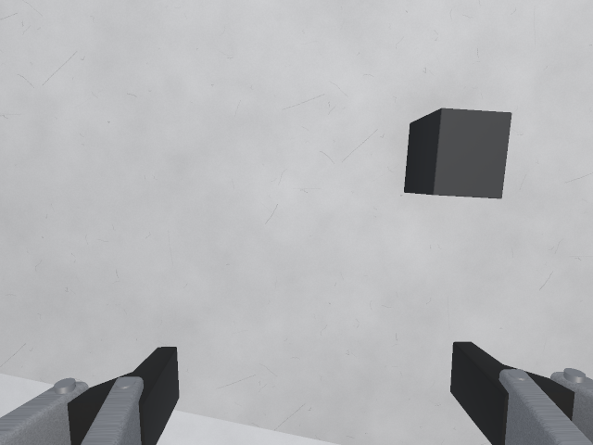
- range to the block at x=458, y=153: 193 mm
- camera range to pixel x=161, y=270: 246 mm
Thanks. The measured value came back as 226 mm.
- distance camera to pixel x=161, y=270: 226 mm
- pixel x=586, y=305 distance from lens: 237 mm
